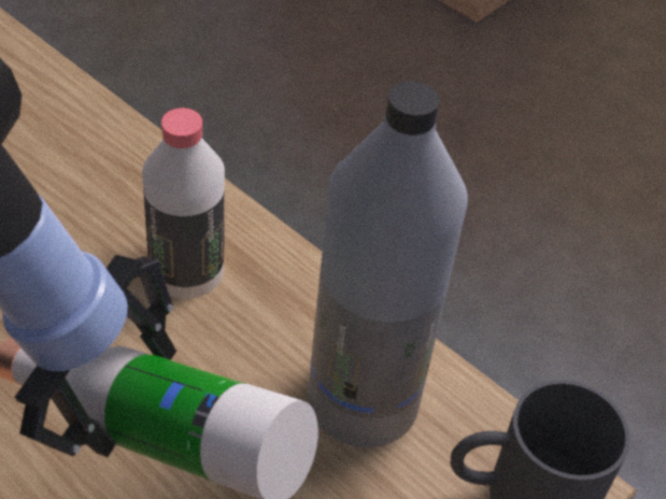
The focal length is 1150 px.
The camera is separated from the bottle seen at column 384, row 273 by 722mm.
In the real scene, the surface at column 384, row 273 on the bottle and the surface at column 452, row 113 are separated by 1520mm, point to point.
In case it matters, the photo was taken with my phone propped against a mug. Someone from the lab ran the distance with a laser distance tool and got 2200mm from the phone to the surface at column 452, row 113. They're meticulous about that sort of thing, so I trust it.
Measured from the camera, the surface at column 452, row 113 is 2200mm away.
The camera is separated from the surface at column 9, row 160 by 565mm.
